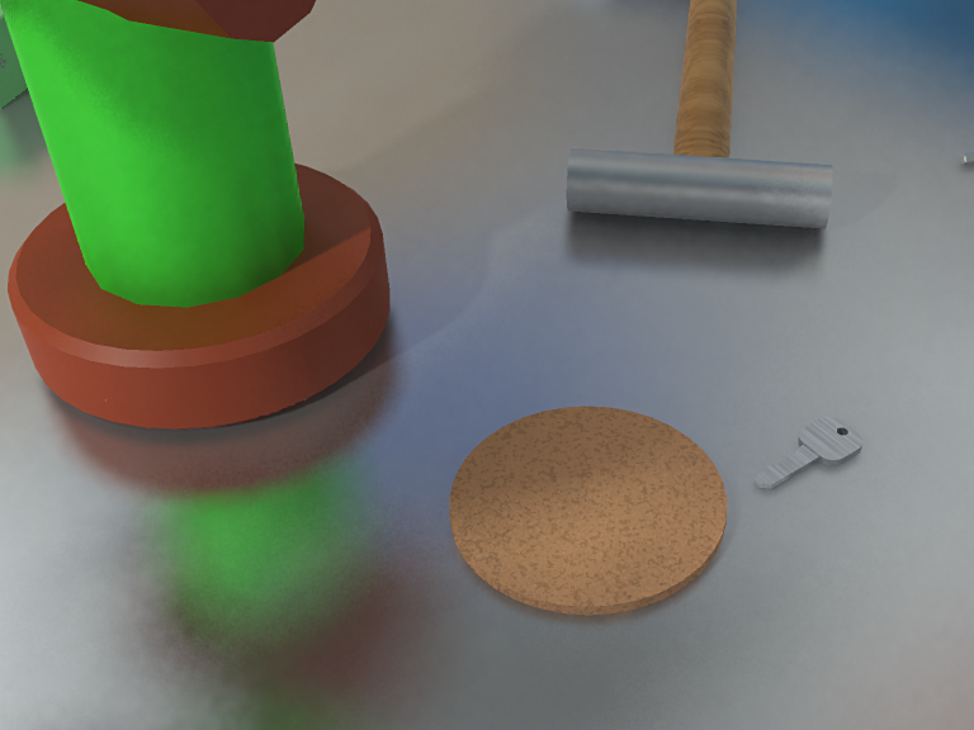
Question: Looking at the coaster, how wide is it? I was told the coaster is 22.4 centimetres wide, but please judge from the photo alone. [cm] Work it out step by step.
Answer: Distance from the camera ≈ 39.7 cm
Edge pixels: (449, 510), (726, 510)
Size in the image = 726 - 449 = 277 px
Focal length ≈ 1230 px
Real size = distance from the camera × size in the image / focal length = 39.7 × 277 / 1230 = 8.9 cm
